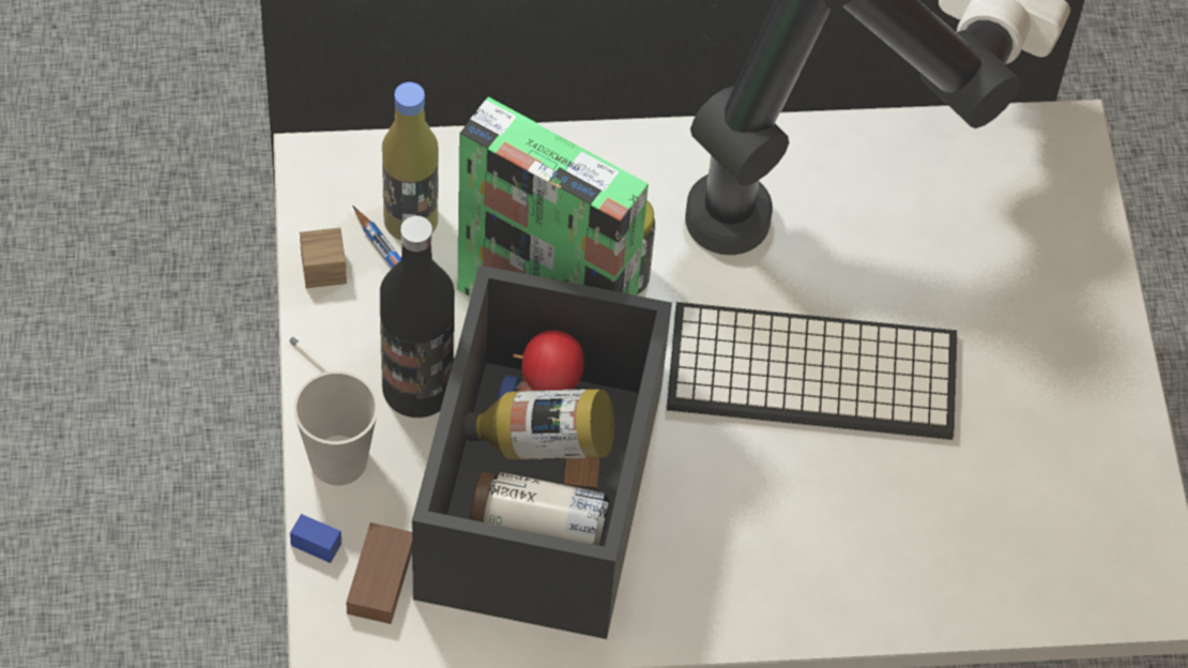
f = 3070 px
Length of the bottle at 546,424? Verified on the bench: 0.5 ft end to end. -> 0.5 ft
